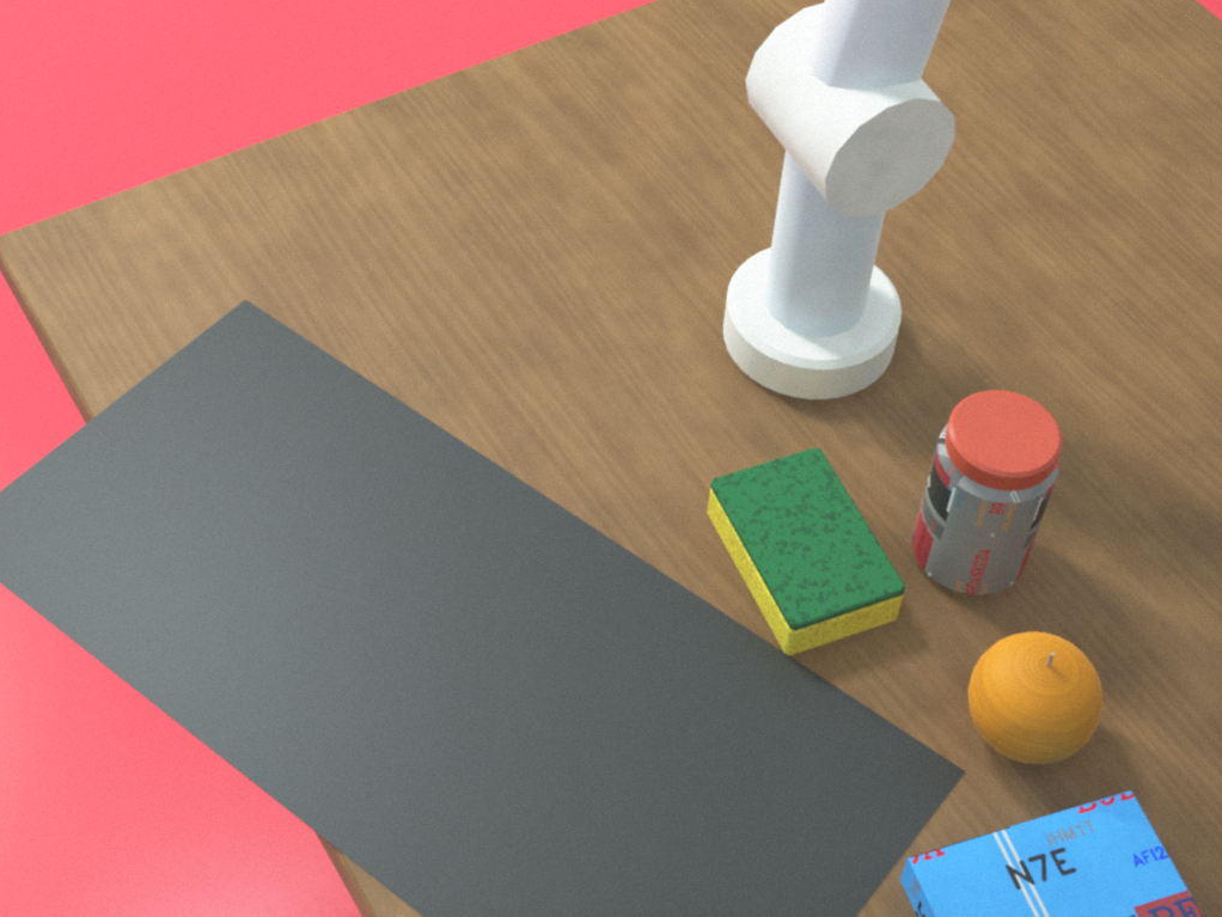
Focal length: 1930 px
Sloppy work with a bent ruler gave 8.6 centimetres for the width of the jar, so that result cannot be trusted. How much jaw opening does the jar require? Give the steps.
Distance ~ 101.6 cm
Opposite edges: (929, 476), (1045, 508)
Size in pixels = sqrt((1045 - 929)**2 + (508 - 476)**2) = 120 px
Real size = distance * size in pixels / focal length = 101.6 * 120 / 1930 = 6.3 cm
